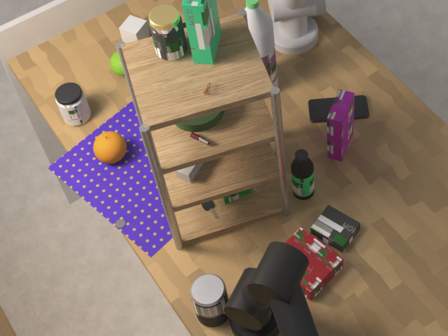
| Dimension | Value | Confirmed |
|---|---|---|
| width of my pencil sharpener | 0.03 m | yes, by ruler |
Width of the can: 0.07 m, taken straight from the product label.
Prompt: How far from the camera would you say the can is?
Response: about 1.69 m

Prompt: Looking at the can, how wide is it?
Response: 0.07 m

